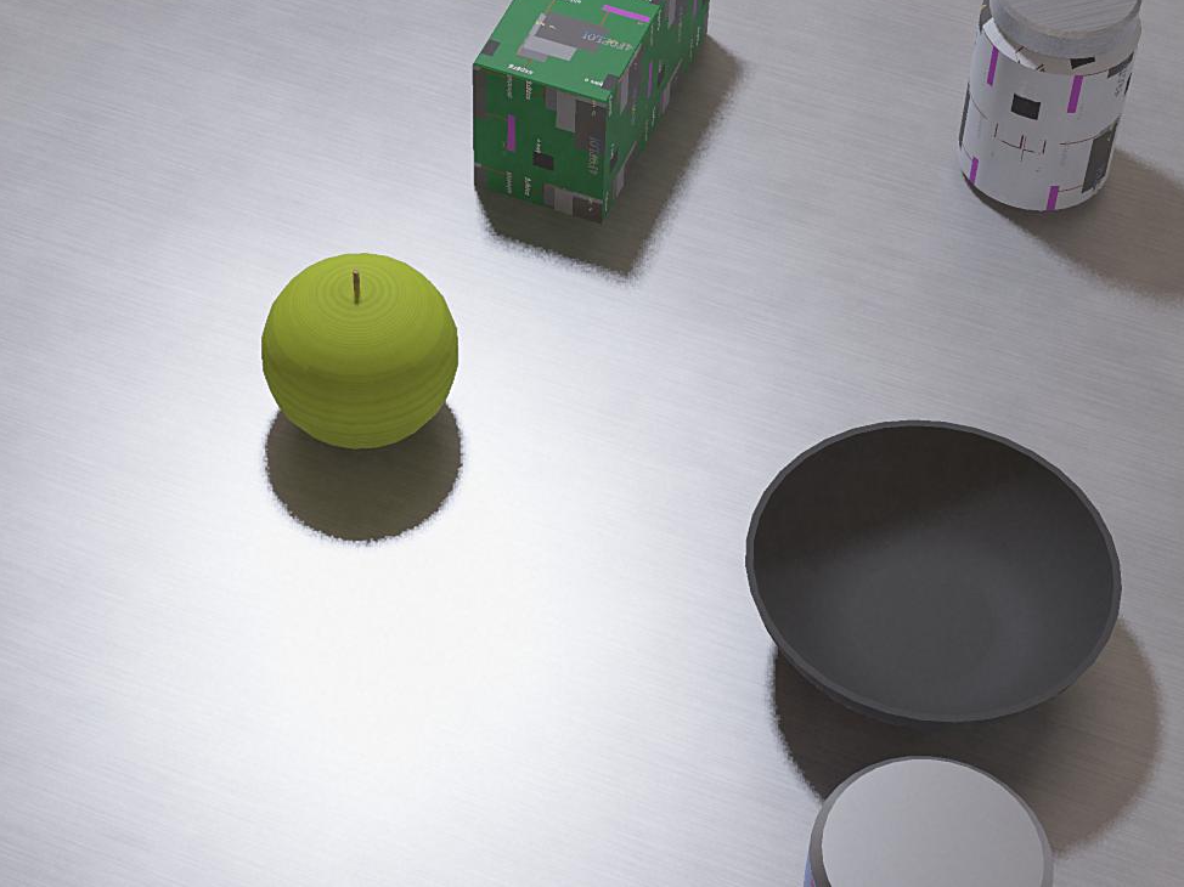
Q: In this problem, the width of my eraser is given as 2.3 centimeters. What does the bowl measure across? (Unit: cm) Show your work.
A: Depth ≈ 104.4 cm
Edges: (746, 538), (1117, 612)
Apparent size = √((1117 − 746)² + (612 − 538)²) = 378 px
Focal length ≈ 2790 px
Physical size = depth × apparent size / focal length = 104.4 × 378 / 2790 = 14.1 cm
